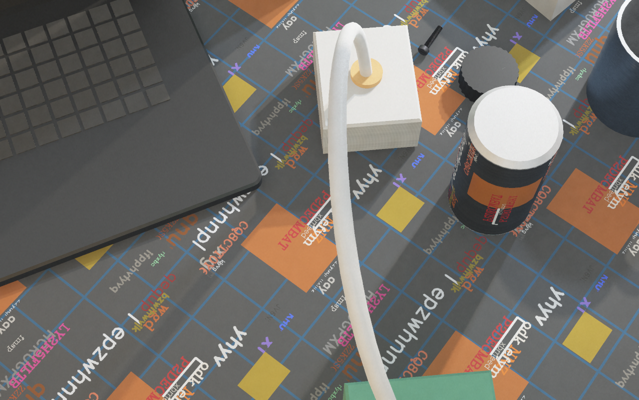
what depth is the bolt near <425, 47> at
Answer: Approximately 85 centimetres.
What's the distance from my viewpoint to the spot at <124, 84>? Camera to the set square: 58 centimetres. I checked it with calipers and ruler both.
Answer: Looks like 83 centimetres.
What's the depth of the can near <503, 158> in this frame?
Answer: Approximately 67 centimetres.
